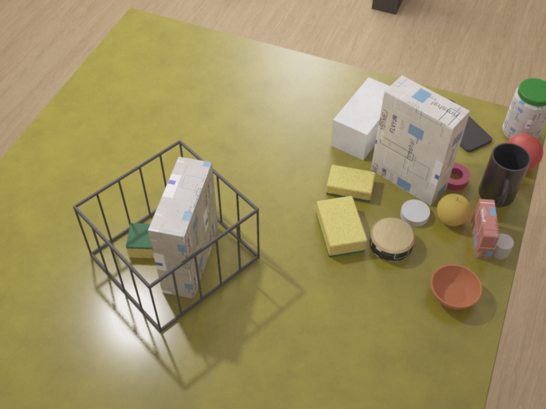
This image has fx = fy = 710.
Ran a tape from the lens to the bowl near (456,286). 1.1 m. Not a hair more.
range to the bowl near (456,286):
1.1 m.
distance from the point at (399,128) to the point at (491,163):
0.16 m.
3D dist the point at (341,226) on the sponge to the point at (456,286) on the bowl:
0.2 m.
